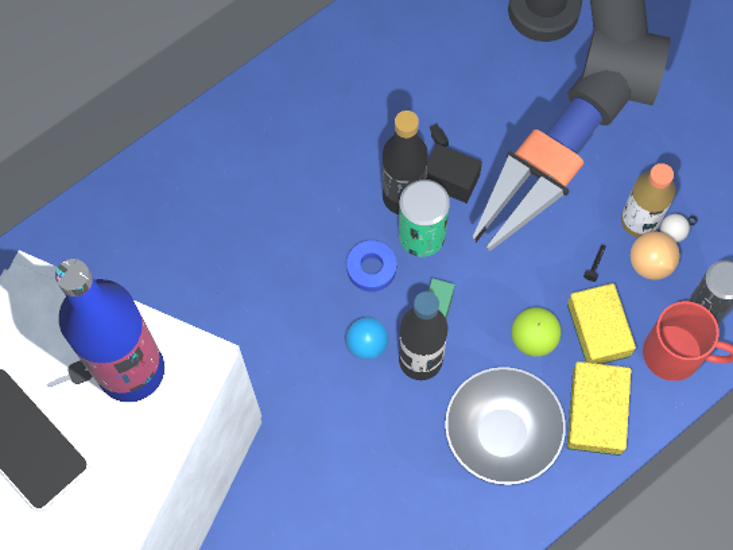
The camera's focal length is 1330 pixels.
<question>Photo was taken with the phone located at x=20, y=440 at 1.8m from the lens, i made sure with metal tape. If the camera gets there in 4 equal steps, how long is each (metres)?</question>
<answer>0.45m</answer>
